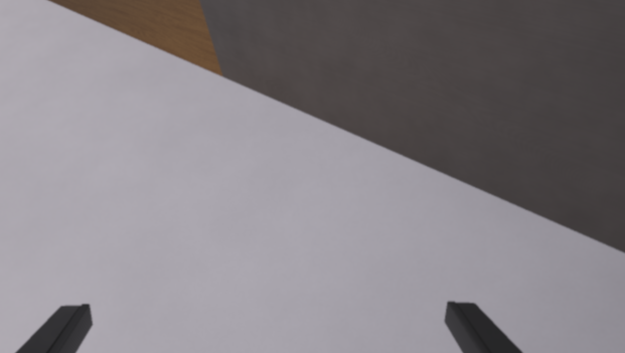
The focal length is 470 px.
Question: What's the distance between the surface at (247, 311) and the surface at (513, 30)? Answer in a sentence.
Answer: My estimate is 46.8 cm.

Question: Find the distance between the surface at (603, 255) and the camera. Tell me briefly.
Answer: About 17.8 cm from the camera.

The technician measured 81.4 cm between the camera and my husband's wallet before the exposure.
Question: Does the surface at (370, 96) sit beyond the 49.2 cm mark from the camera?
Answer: Yes

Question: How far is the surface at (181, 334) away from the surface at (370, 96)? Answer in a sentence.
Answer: I get 60.4 cm.

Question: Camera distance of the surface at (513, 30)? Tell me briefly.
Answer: Approximately 52.3 cm.

